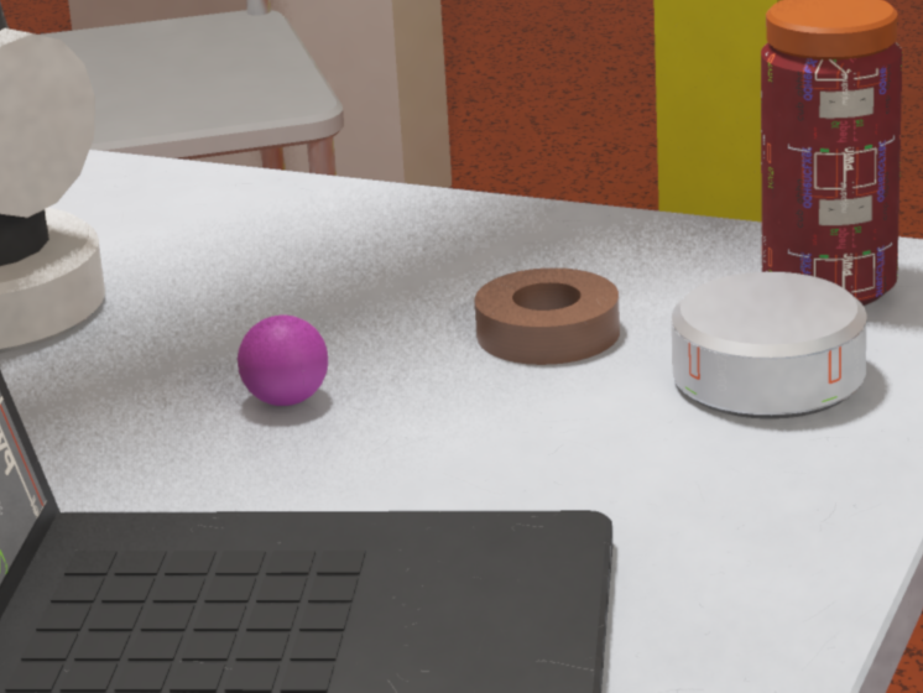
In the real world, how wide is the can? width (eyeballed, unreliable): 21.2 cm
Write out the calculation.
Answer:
Depth: about 96.2 cm
Edge pixels: (672, 345), (865, 345)
Apparent size = 865 - 672 = 193 px
Focal length: about 2240 px
Real size = depth * apparent size / focal length = 96.2 * 193 / 2240 = 8.3 cm
